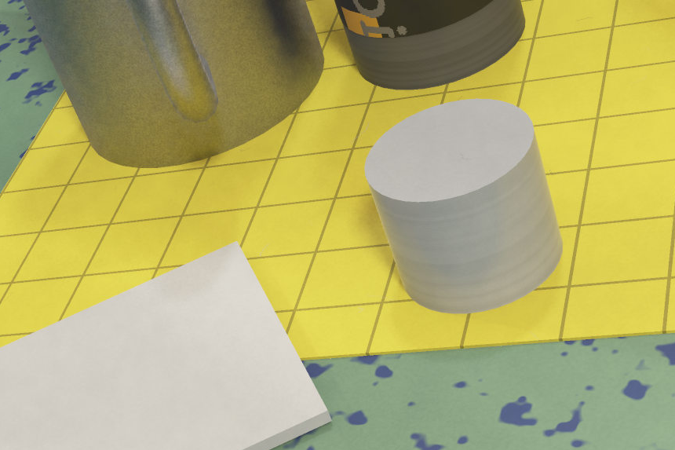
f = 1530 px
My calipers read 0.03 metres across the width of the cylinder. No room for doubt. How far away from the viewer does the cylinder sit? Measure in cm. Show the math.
Actual size = 3.0 cm (from the question)
Endpoints: (383, 228), (548, 185)
Size in the image = √((548 − 383)² + (228 − 185)²) = 171 px
Distance = focal length × actual size ÷ size in the image = 1530 × 3.0 ÷ 171 = 26.8 cm
